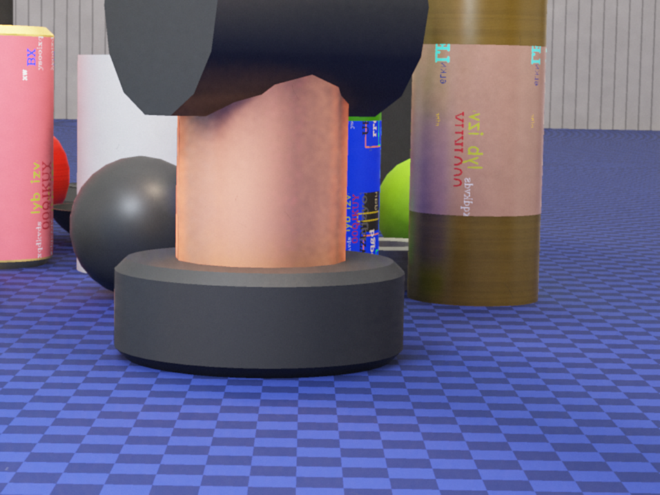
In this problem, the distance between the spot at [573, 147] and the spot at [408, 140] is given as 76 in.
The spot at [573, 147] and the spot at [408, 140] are 76 in apart.
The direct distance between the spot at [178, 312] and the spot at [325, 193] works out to 4 in.
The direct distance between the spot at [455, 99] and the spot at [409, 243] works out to 4 in.
